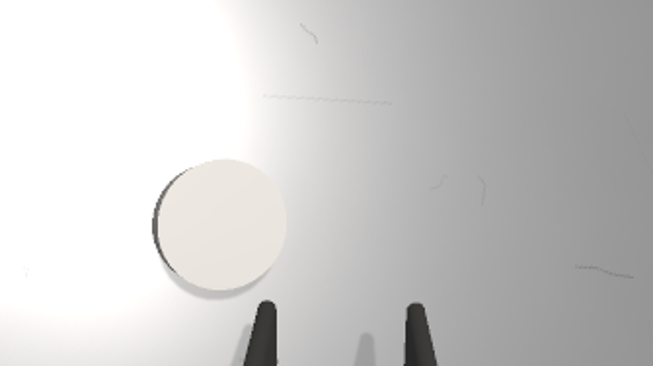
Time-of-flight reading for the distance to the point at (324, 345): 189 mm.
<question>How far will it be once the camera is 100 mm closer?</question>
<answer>89 mm</answer>
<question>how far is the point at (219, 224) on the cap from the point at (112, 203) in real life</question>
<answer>31 mm</answer>
